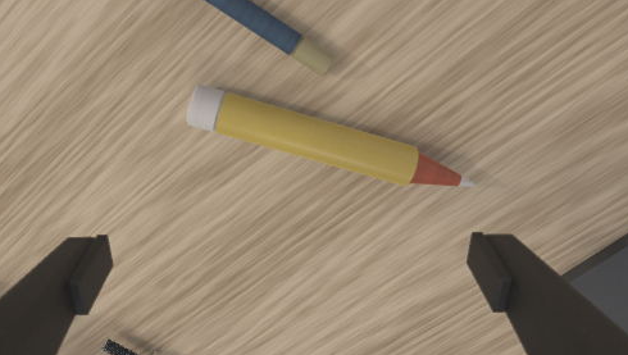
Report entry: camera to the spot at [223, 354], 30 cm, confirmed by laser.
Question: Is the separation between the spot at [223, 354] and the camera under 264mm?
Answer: No.

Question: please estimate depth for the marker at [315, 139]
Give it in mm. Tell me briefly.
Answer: The depth of the marker at [315, 139] is 216mm.

